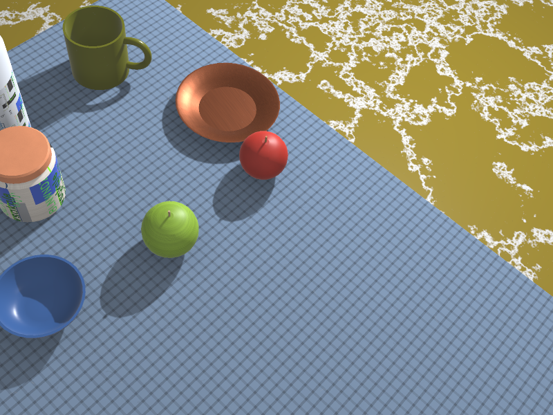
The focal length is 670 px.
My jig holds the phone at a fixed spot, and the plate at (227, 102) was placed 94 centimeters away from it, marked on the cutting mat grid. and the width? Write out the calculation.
Distance from the camera ≈ 94.0 cm (given)
Edge pixels: (175, 102), (279, 102)
Apparent span = 279 − 175 = 104 px
True span = distance from the camera × apparent span ÷ focal length = 94.0 × 104 ÷ 670 = 14.6 cm
